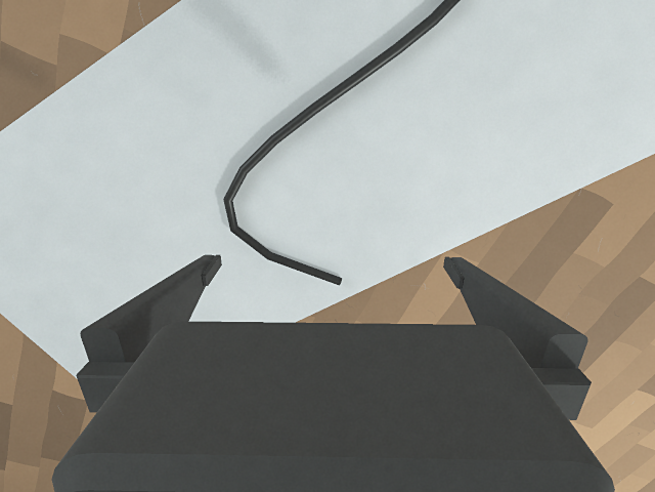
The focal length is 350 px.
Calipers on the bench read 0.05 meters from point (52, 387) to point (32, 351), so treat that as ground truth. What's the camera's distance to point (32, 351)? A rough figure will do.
0.34 meters.
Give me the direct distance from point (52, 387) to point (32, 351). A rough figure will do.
Straight line: 0.05 meters.
